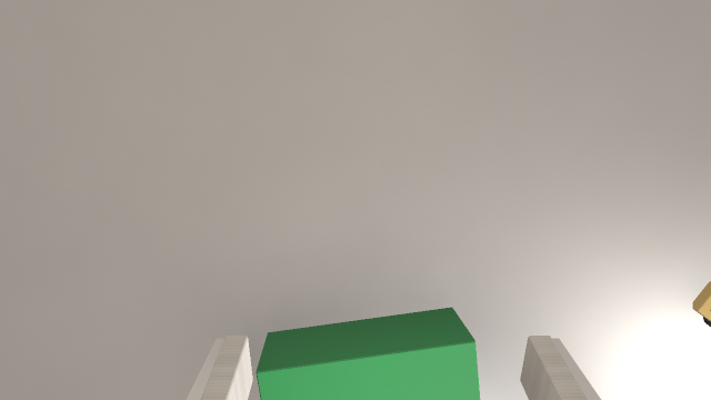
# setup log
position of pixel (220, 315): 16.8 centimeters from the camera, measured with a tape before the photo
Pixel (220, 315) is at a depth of 16.8 centimeters.
